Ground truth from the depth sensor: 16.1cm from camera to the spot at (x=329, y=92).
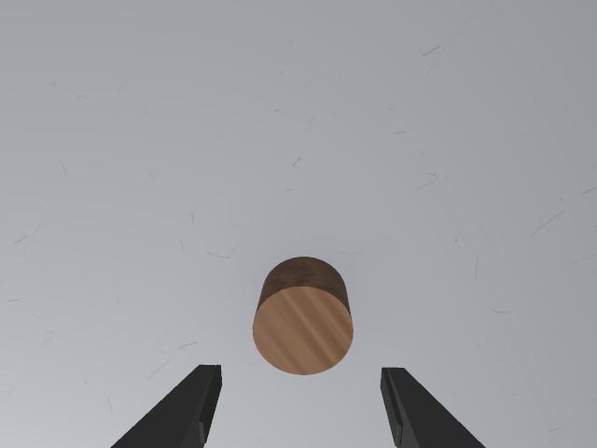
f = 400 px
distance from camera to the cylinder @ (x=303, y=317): 15.6cm
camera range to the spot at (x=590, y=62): 15.5cm
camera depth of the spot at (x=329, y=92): 16.1cm
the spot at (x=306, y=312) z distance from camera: 15.5cm
